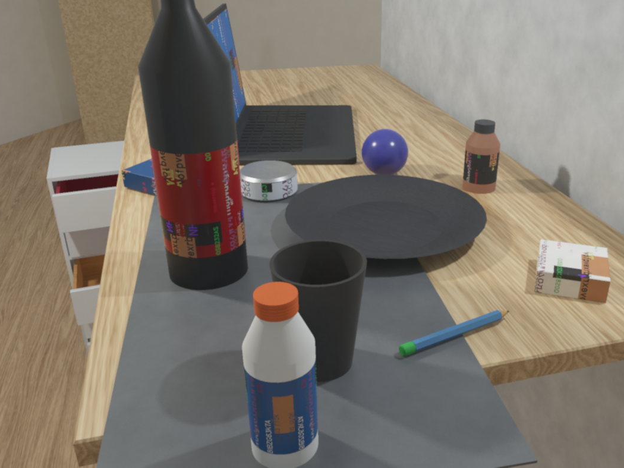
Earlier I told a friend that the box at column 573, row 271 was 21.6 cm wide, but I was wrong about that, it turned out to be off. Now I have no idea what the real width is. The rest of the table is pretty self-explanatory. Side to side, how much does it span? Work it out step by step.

Depth: about 68.1 cm
Edges: (537, 265), (609, 276)
Apparent size = sqrt((609 - 537)^2 + (276 - 265)^2) = 73 px
Focal length: about 630 px
Actual size = depth * apparent size / focal length = 68.1 * 73 / 630 = 7.9 cm
